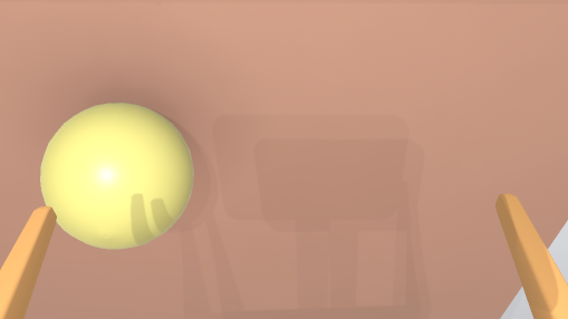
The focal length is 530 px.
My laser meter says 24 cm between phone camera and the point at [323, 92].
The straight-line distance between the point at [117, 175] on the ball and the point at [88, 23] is 6.3 cm.
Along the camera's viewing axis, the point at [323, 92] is 24 cm out.
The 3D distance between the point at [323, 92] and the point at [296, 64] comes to 2 cm.
